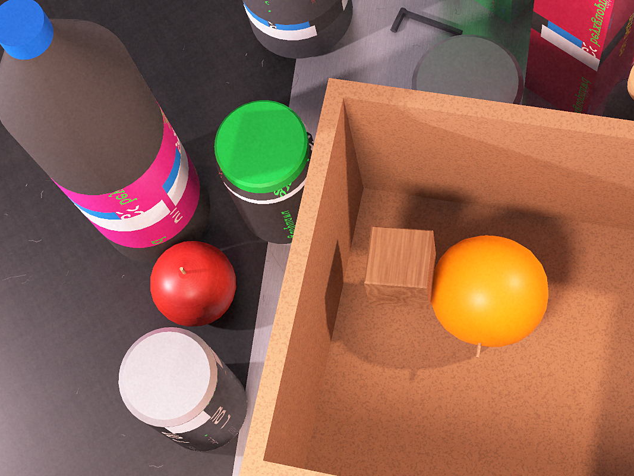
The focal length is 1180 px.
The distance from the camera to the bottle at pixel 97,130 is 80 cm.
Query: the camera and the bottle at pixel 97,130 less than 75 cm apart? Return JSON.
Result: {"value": false}
